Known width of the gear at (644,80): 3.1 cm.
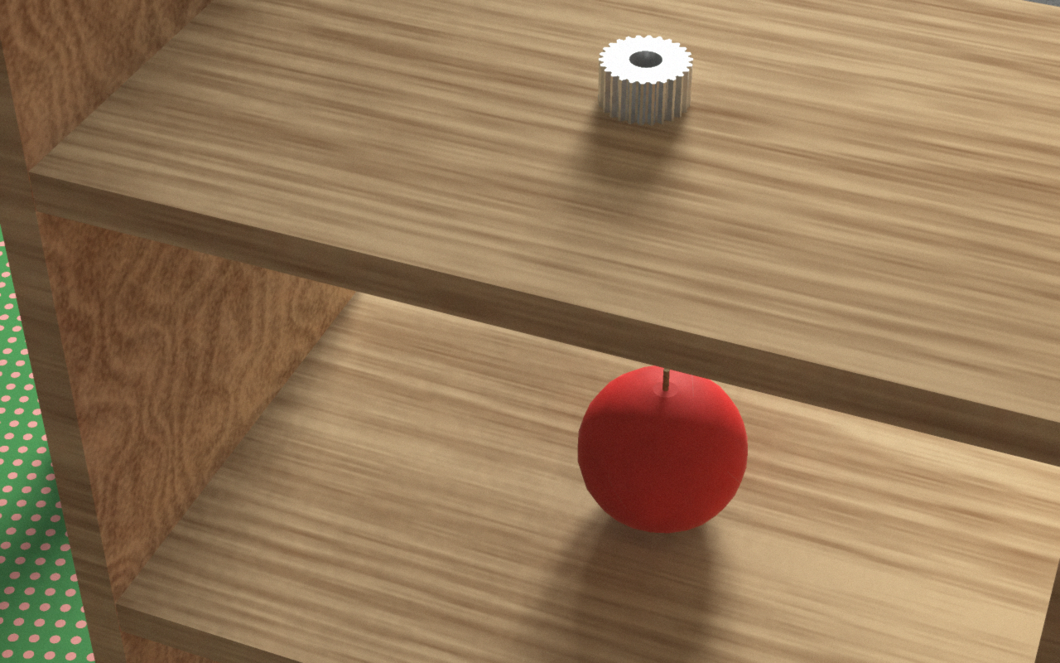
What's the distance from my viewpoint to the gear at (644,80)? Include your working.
Physical span ~ 3.1 cm (given)
Endpoints: (599, 79), (691, 82)
Apparent span = sqrt((691 - 599)**2 + (82 - 79)**2) = 92 px
Focal length ~ 1910 px
Depth = focal length * physical span / apparent span = 1910 * 3.1 / 92 = 64.4 cm
